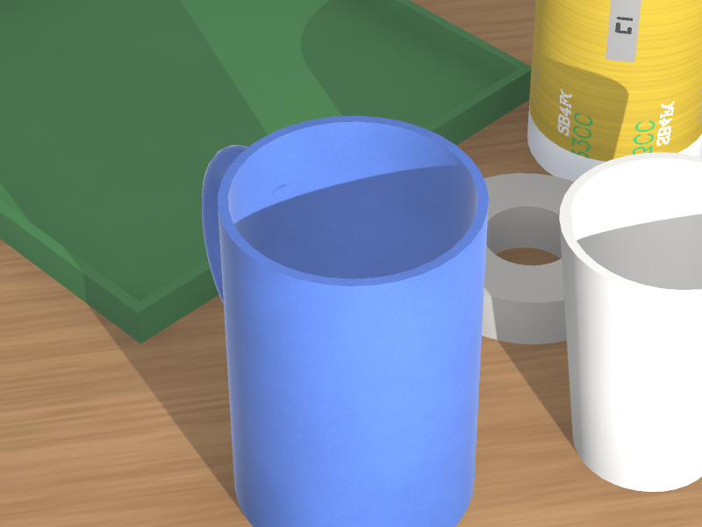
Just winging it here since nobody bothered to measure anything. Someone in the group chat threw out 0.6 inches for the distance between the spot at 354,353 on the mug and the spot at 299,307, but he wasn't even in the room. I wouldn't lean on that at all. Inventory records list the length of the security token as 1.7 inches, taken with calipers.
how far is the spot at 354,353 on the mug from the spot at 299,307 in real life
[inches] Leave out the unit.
0.8
